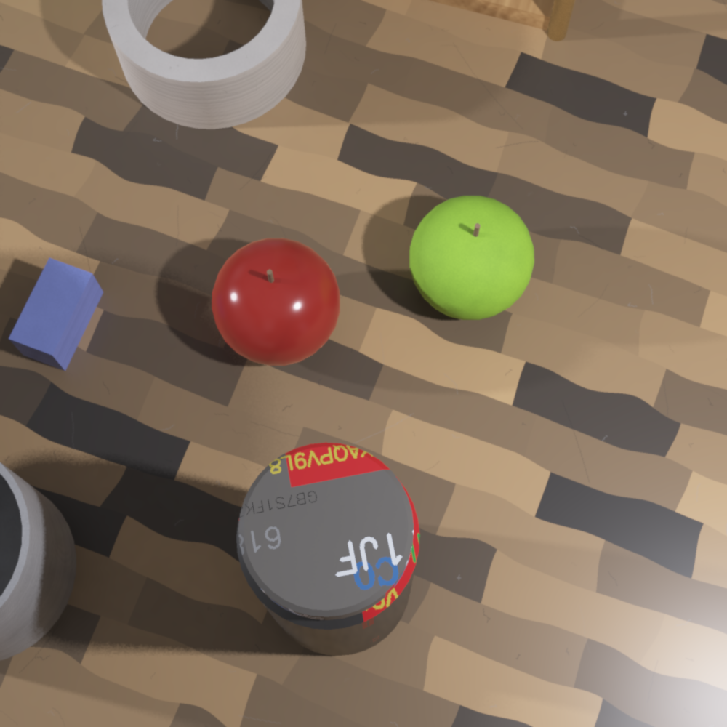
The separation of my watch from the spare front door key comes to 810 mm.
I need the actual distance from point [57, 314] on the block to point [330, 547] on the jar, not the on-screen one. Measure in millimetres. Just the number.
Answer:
232
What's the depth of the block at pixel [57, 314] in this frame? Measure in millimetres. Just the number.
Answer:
590
